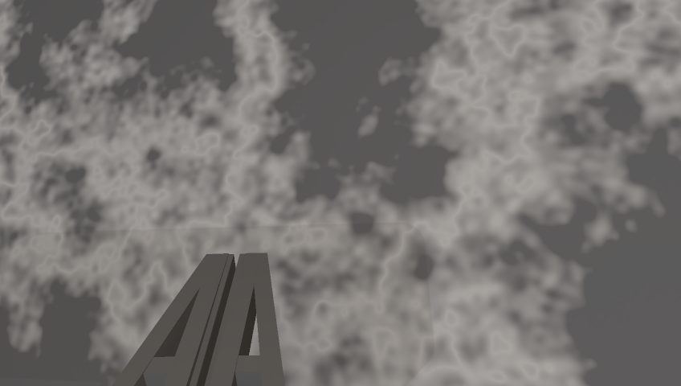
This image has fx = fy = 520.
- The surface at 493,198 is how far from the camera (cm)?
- 10 cm
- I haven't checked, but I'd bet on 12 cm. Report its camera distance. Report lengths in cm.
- 10 cm
